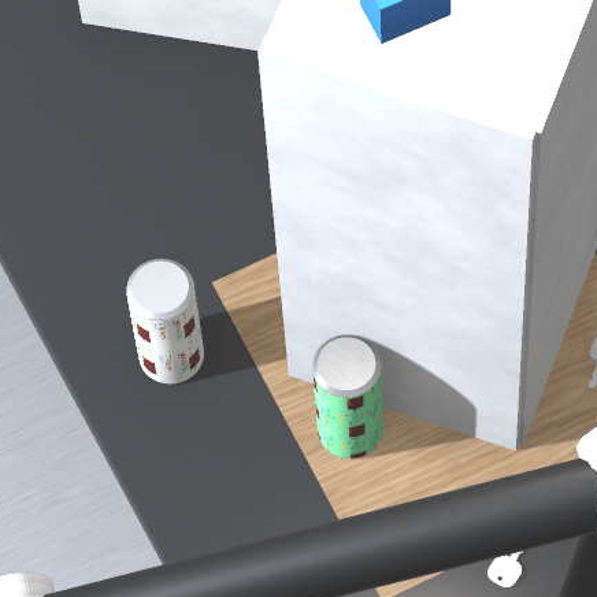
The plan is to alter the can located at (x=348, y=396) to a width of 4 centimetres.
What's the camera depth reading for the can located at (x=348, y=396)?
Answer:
The camera is 271 centimetres from the can located at (x=348, y=396).
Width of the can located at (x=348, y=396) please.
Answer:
5 centimetres or so.
